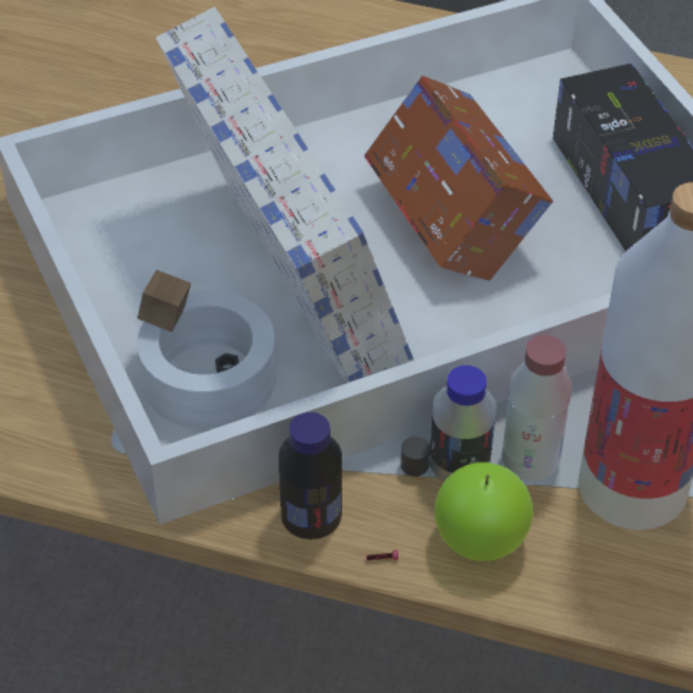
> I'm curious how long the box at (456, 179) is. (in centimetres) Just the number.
17
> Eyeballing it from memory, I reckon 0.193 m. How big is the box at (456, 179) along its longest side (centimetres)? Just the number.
17
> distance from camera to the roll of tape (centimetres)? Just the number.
131.1
